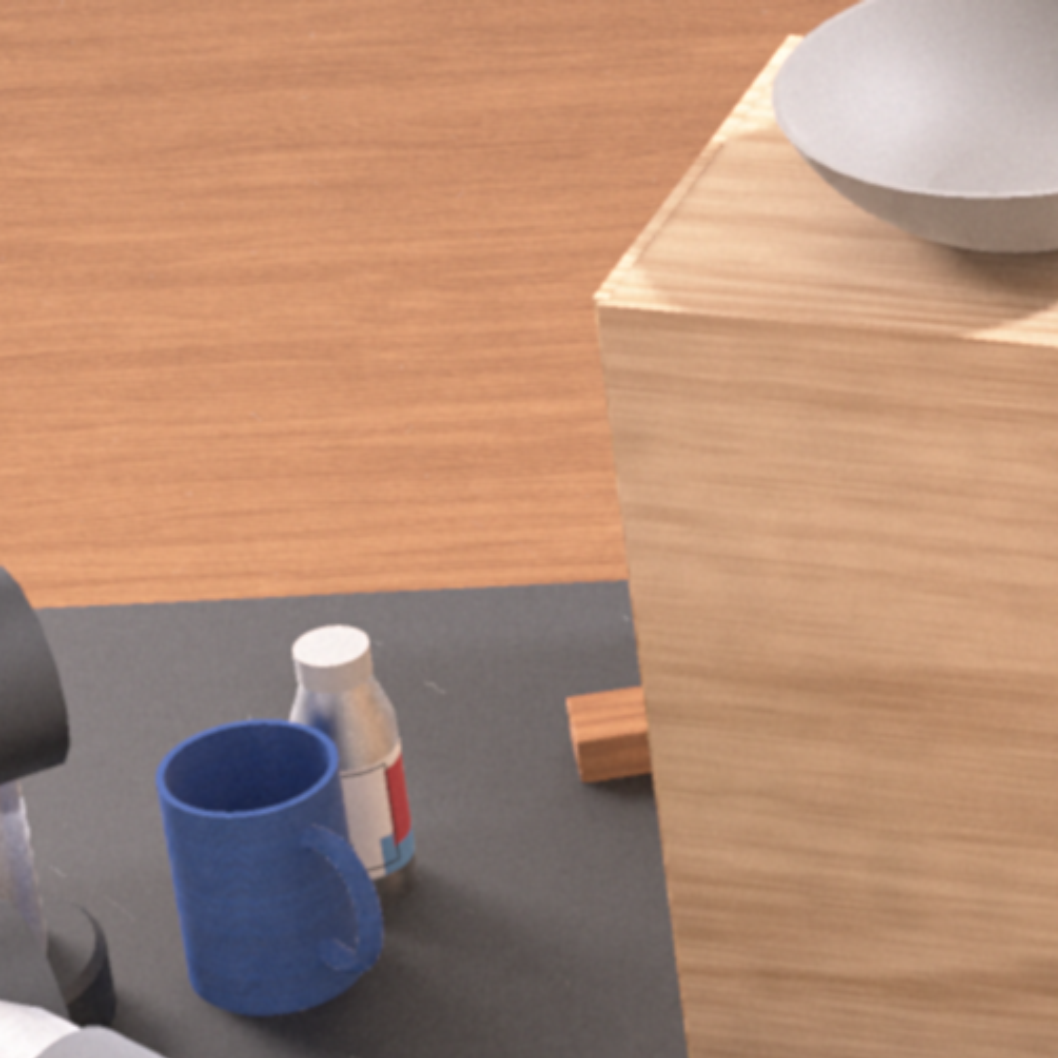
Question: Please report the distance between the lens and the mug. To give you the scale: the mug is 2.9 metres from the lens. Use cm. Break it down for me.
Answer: Depth ≈ 290.0 cm (given)
No estimate is needed, so the answer is 290.0 cm.
